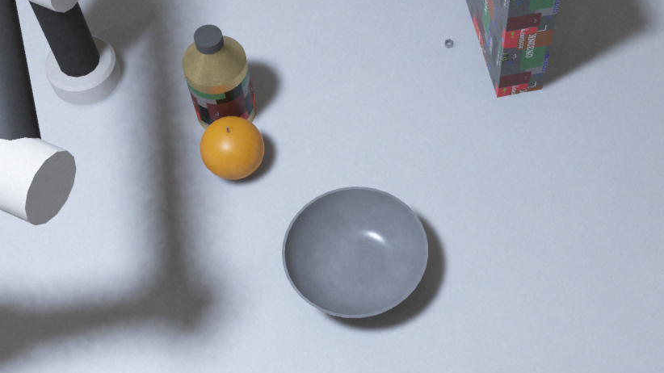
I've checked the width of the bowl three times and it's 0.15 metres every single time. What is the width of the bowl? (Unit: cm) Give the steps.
True span: about 15.0 cm (from the question)
No estimate is needed, so the answer is 15.0 cm.
